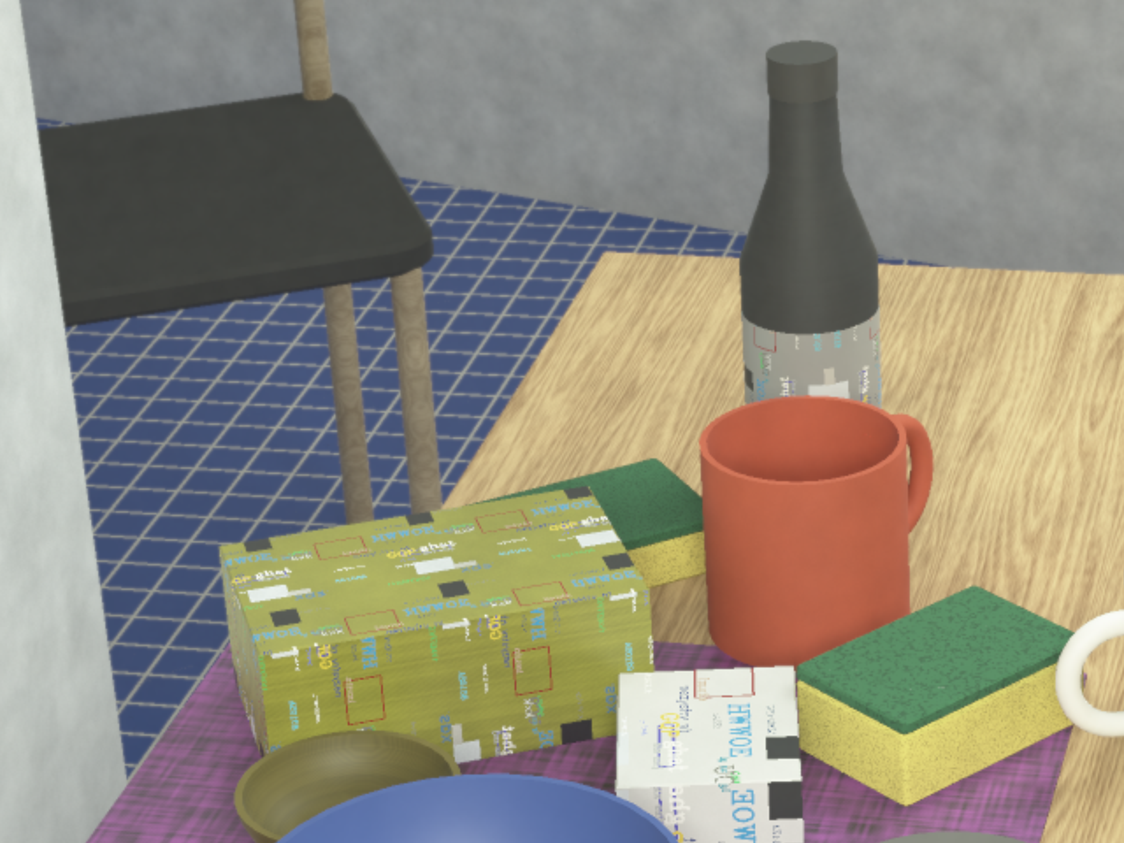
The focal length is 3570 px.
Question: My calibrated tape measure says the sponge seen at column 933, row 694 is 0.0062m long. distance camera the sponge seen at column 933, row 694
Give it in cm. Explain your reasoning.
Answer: 0.0062m can't be right, so I'll go by the picture.
Physical span ≈ 11.6 cm
Edges: (811, 754), (1074, 633)
Span in pixels = sqrt((1074 - 811)^2 + (754 - 633)^2) = 289 px
Distance from the camera = focal length * physical span / span in pixels = 3570 * 11.6 / 289 = 143.3 cm
